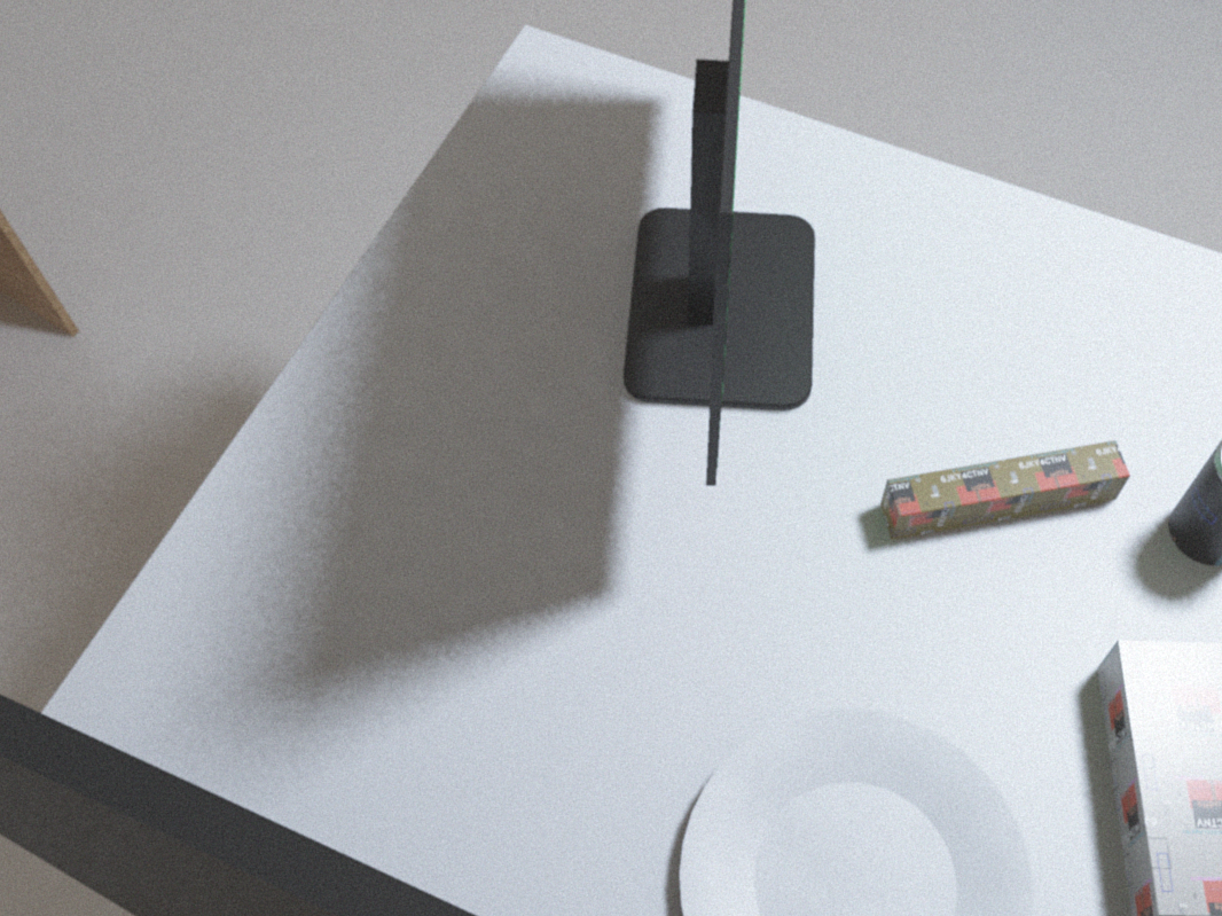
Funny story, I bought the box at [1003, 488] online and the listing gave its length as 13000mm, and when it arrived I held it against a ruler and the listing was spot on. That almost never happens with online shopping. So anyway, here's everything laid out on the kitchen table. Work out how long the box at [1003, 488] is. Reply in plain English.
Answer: It looks closer to 208mm, so I'd double-check that 13000mm.
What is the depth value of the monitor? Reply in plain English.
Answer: Around 1271mm.
